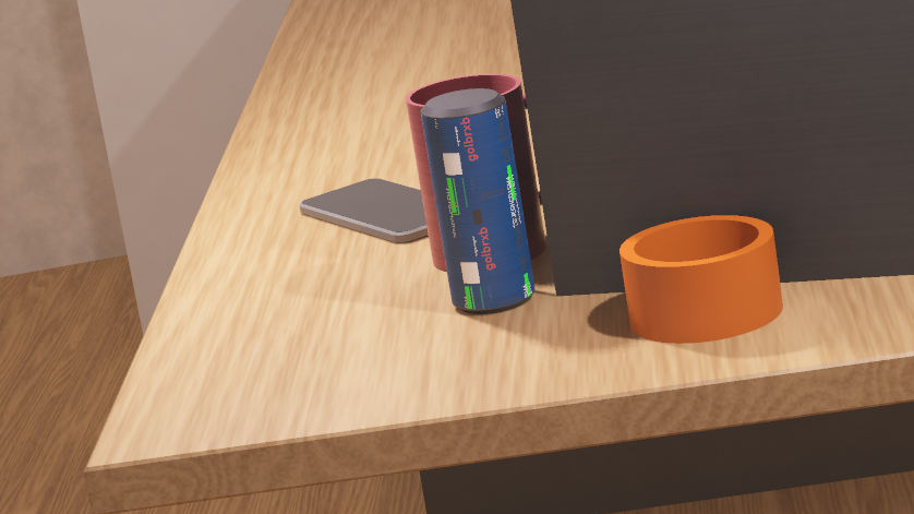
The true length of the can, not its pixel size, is 0.14 meters.
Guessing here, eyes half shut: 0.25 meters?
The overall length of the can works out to 0.14 meters.
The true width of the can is 0.05 meters.
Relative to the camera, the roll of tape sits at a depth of 1.64 meters.
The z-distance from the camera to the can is 1.73 meters.
